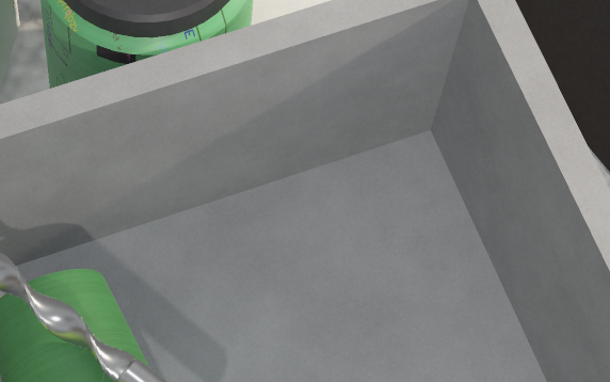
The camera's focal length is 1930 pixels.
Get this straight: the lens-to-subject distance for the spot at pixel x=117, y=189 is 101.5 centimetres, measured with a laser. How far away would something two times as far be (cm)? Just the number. 203
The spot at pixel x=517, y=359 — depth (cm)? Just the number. 105.3
